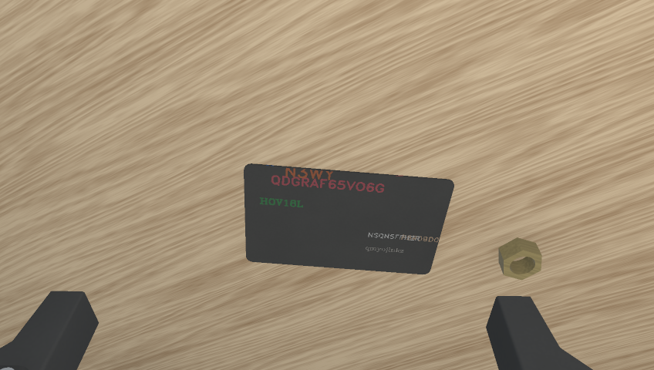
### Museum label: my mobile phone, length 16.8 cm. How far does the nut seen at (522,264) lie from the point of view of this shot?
21.5 cm

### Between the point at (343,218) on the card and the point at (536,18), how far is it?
10.5 cm

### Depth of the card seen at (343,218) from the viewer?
20.5 cm

